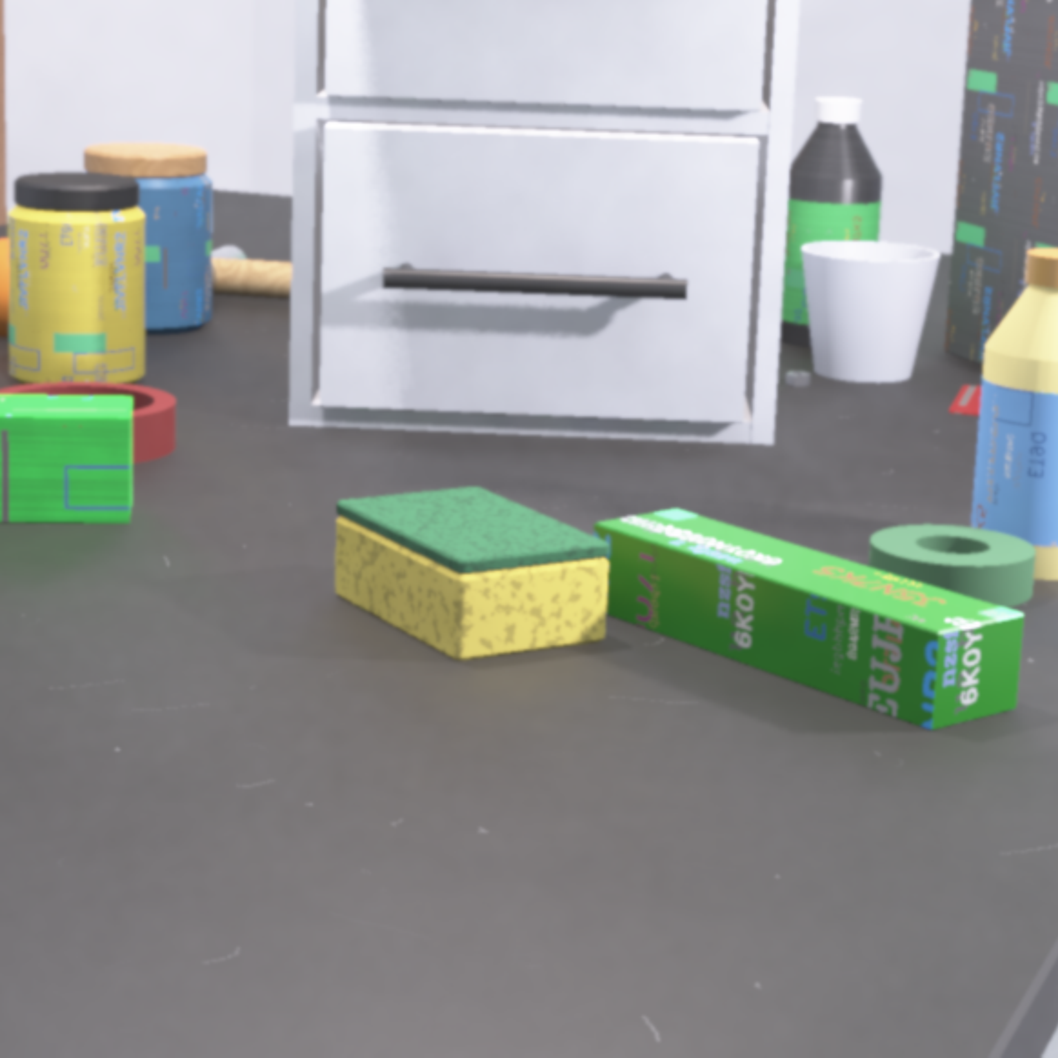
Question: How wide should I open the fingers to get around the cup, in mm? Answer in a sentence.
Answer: My estimate is 69 mm.

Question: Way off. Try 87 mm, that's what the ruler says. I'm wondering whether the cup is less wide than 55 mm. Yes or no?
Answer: no

